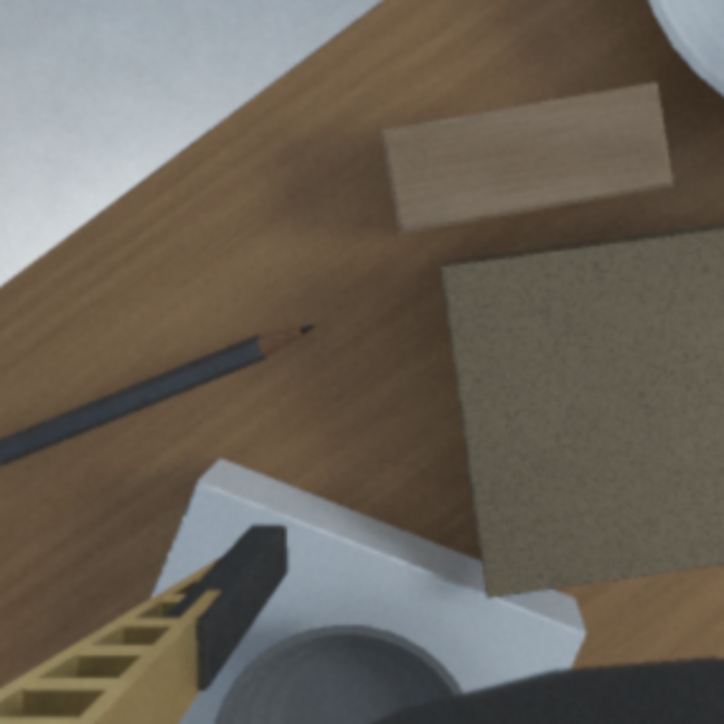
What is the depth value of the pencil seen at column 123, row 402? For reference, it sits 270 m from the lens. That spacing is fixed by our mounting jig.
270 m can't be right. It looks like about 267 mm.

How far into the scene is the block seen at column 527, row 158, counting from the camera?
Roughly 215 mm

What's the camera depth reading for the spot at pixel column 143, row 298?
Roughly 268 mm

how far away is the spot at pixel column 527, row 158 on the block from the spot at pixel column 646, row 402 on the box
Roughly 87 mm

